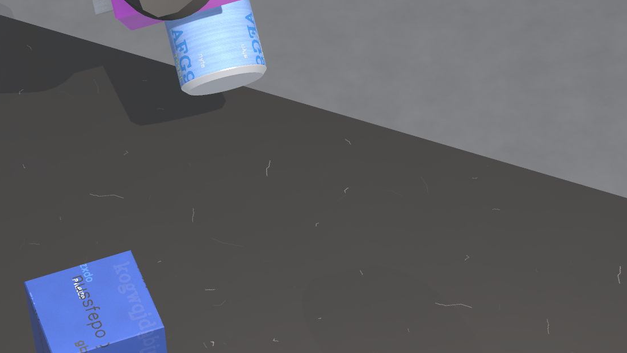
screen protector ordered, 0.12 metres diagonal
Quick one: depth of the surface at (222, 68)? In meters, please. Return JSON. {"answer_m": 1.52}
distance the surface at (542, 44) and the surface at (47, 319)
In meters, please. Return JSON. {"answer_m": 1.47}
